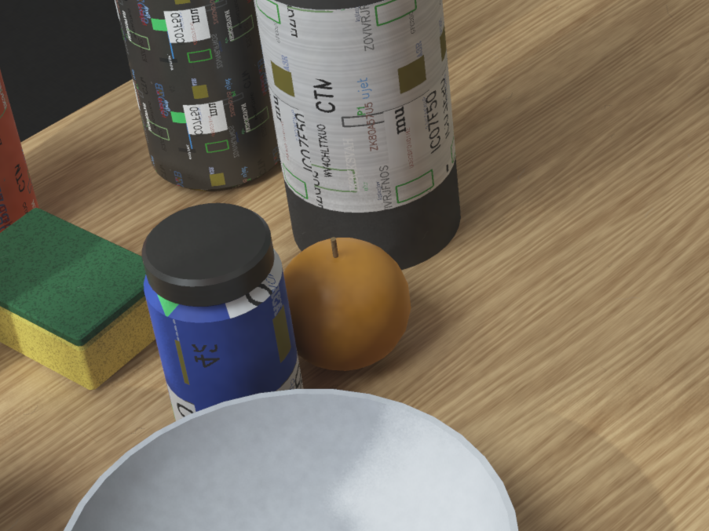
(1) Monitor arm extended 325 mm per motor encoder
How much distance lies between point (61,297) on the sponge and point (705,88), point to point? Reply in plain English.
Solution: The direct distance between point (61,297) on the sponge and point (705,88) works out to 378 mm.
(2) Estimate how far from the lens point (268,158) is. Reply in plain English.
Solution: Point (268,158) sits 938 mm from the camera.
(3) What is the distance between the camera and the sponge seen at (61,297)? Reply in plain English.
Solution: Along the camera's viewing axis, the sponge seen at (61,297) is 832 mm out.
